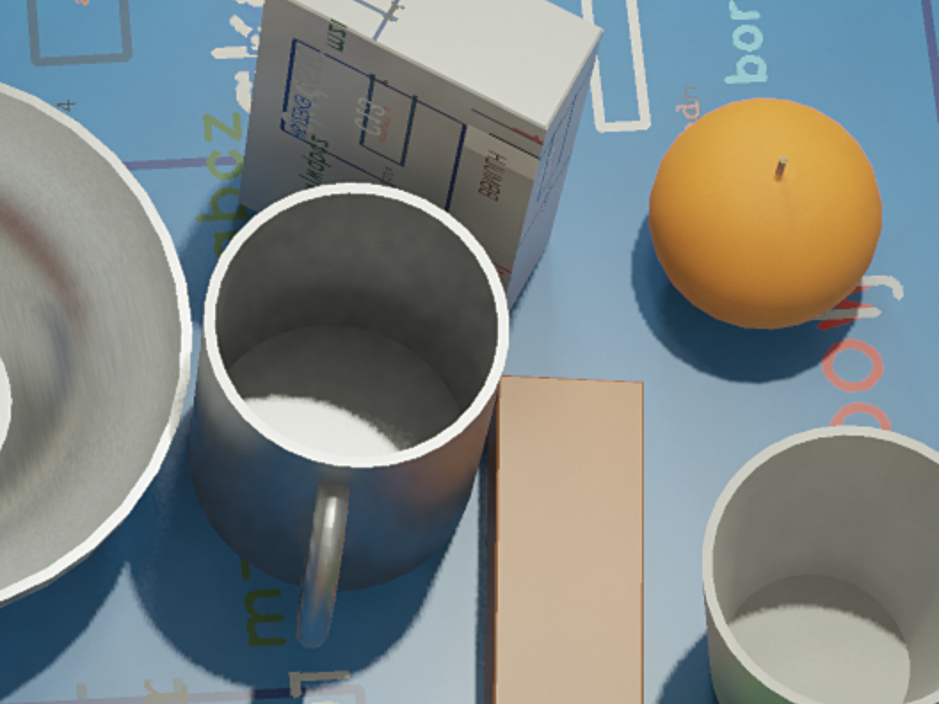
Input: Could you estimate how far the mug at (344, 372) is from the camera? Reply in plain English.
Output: Measured from the camera, the mug at (344, 372) is 1.88 metres away.
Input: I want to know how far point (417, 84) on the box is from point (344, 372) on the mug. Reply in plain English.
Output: Point (417, 84) on the box and point (344, 372) on the mug are 0.15 metres apart.
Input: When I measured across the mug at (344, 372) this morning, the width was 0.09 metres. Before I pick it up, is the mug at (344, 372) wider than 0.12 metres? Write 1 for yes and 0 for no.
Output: 0
